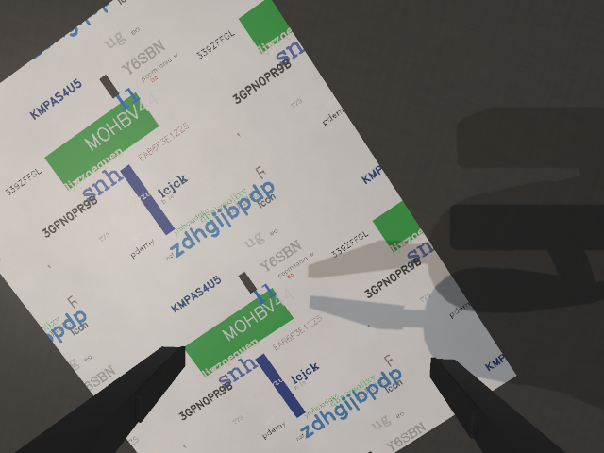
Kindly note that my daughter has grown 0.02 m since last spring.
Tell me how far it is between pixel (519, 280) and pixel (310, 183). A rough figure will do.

Roughly 0.13 m

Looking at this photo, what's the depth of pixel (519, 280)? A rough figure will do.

Roughly 0.18 m

